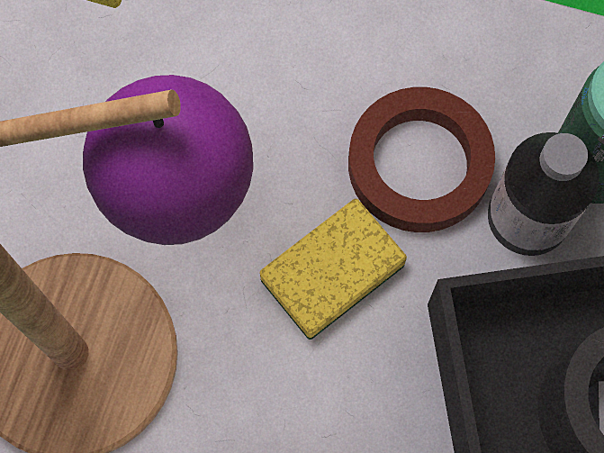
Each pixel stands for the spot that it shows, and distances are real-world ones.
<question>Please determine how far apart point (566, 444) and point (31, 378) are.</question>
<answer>39cm.</answer>
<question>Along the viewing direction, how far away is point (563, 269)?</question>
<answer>82.4cm.</answer>
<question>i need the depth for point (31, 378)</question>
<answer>86.5cm.</answer>
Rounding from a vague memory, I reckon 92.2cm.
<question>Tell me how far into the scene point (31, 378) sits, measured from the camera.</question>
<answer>86.5cm.</answer>
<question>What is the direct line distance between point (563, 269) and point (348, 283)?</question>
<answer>15.8cm.</answer>
